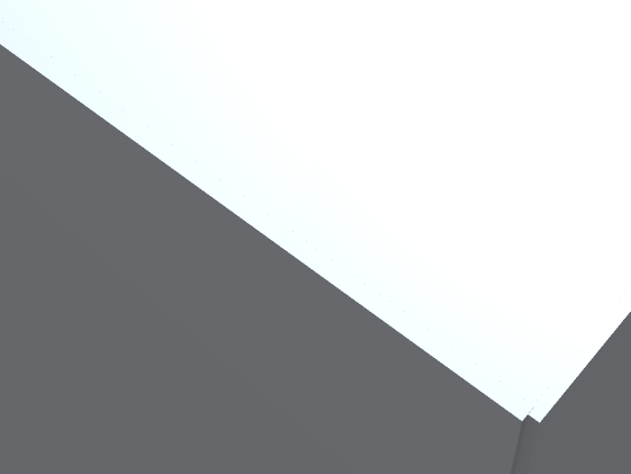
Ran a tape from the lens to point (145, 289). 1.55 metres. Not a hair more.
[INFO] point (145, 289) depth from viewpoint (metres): 1.55
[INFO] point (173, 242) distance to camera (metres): 1.51
